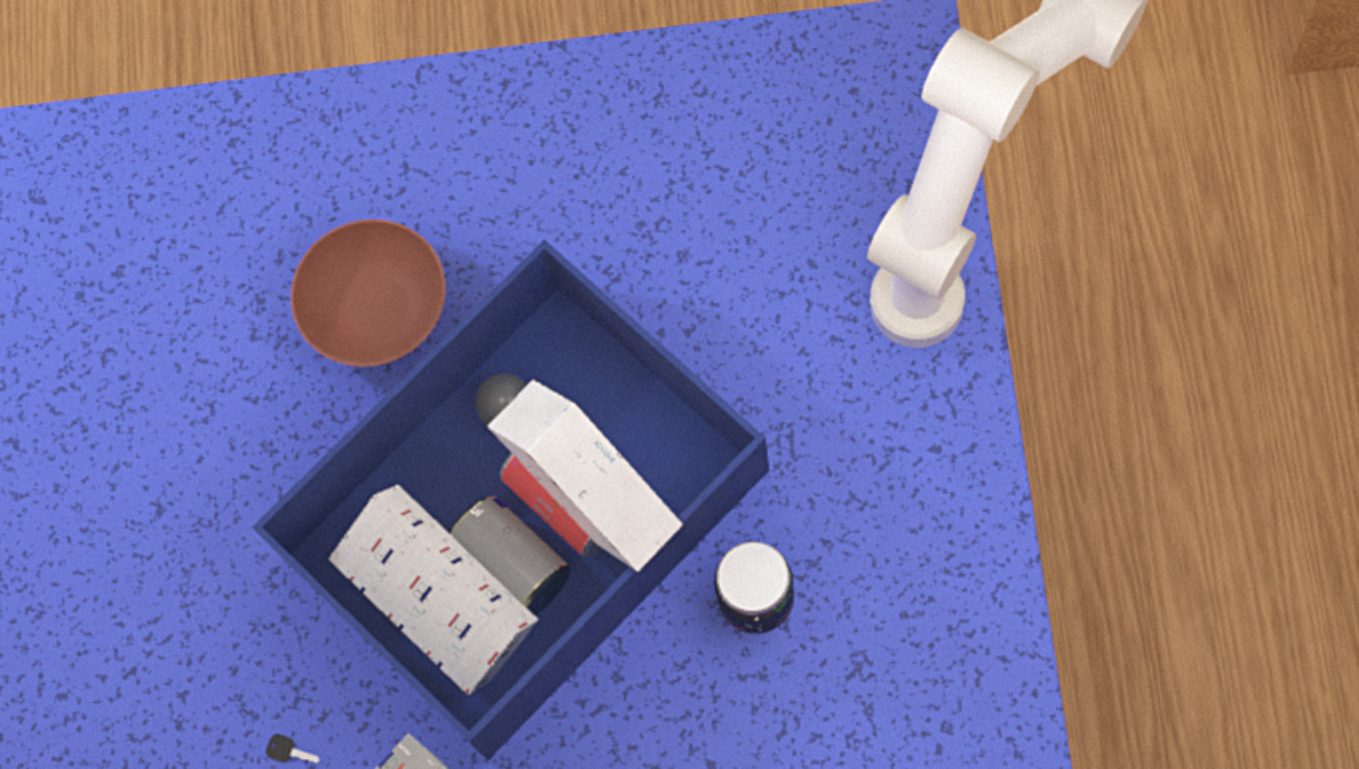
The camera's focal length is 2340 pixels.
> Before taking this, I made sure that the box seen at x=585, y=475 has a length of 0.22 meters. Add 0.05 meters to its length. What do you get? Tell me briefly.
Going by the figure you gave, it's 0.27 meters.
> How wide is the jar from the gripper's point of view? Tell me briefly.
0.08 meters wide.
